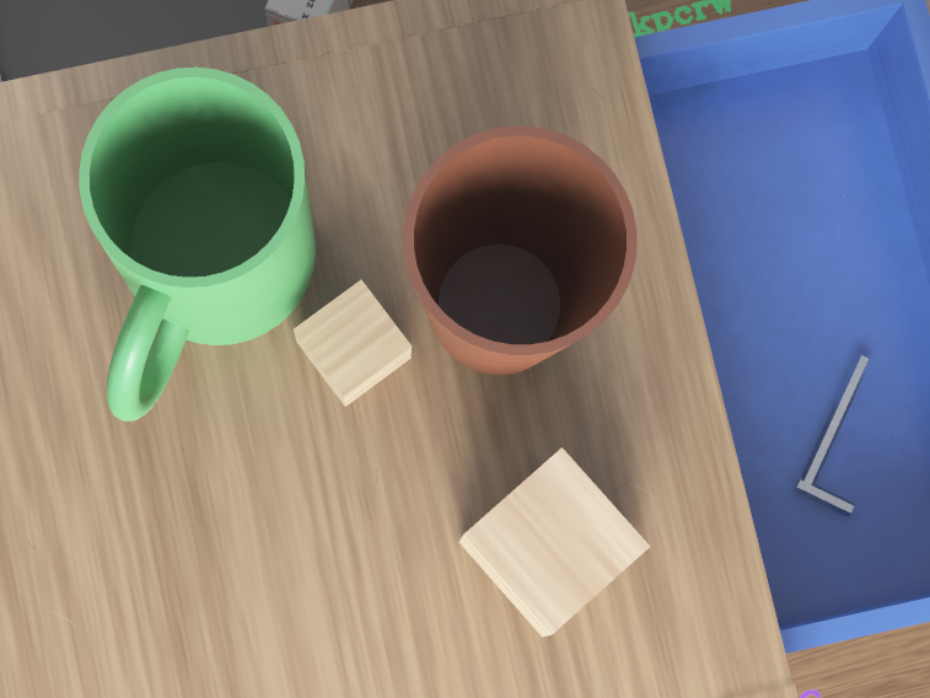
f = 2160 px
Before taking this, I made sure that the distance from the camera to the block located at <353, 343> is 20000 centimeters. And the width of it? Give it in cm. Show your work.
20000 centimeters can't be right, so I'll go by the picture.
Depth ~ 70.0 cm
Edges: (317, 369), (389, 316)
Size in the image = sqrt((389 - 317)**2 + (369 - 316)**2) = 89 px
Actual size = depth * size in the image / focal length = 70.0 * 89 / 2160 = 2.9 cm
